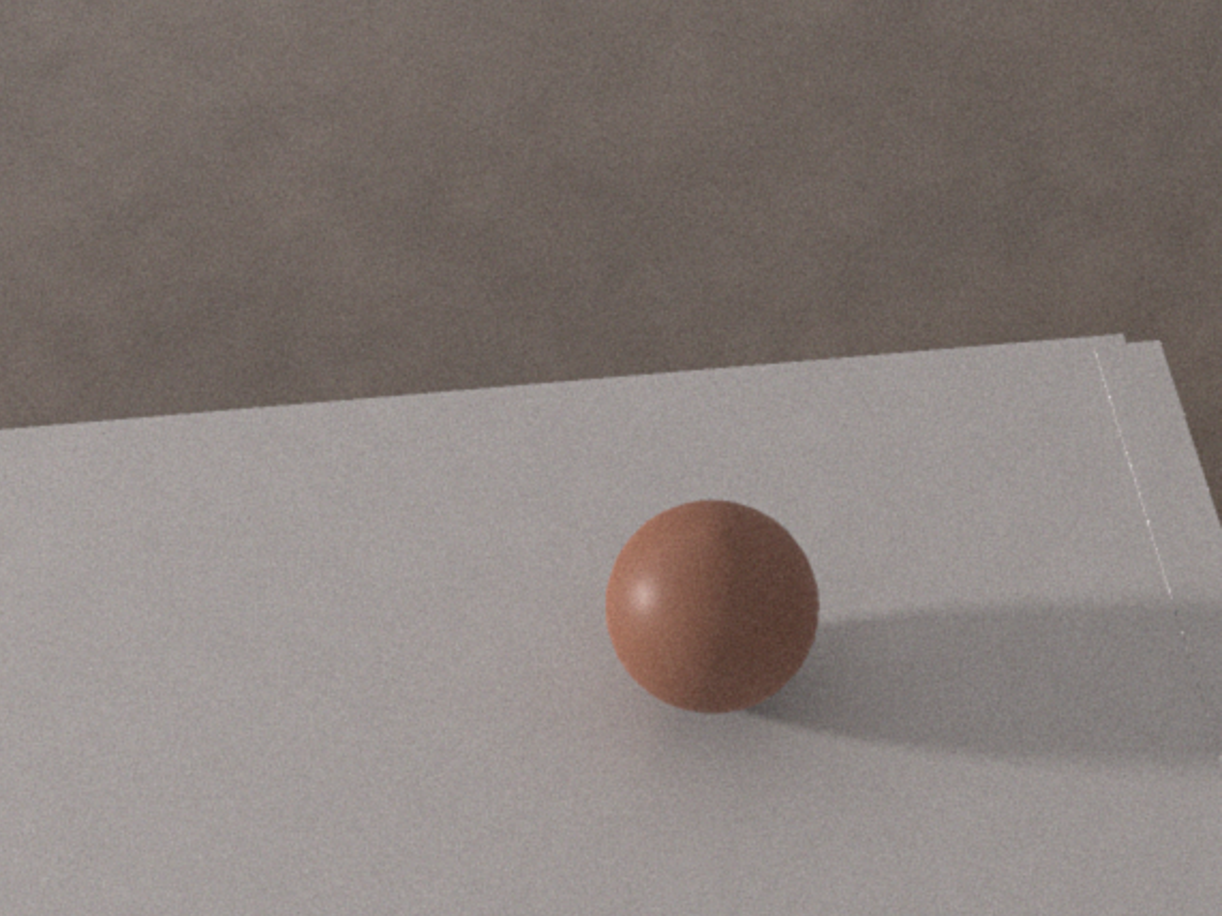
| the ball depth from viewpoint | 68.3 cm. |
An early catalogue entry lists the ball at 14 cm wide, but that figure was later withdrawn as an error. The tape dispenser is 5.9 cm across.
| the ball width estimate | 4.2 cm. |
